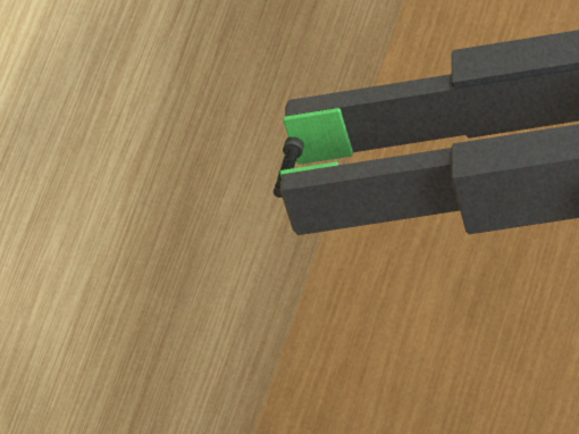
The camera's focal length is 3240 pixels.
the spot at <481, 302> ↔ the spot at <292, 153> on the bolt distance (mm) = 1015
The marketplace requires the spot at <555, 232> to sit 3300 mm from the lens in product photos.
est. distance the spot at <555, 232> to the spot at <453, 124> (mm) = 1033
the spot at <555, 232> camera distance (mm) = 2273
